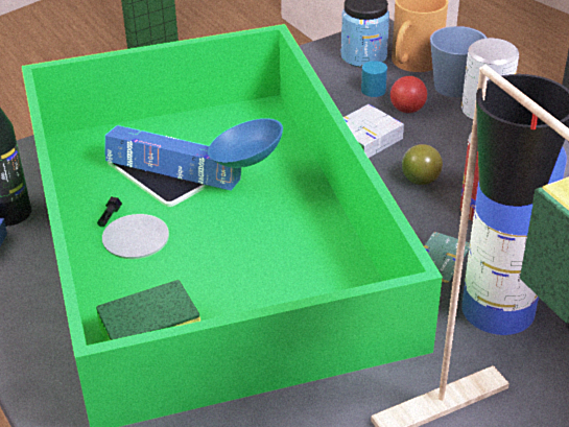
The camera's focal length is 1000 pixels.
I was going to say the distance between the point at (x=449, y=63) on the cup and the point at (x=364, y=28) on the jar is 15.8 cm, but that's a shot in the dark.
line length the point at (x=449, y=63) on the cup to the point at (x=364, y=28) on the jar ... 15.7 cm
